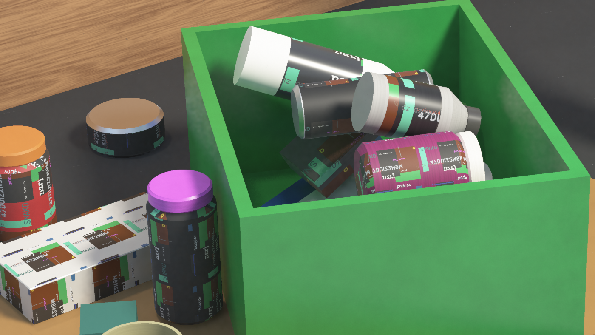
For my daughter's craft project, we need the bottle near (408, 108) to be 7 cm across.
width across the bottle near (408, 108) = 5 cm
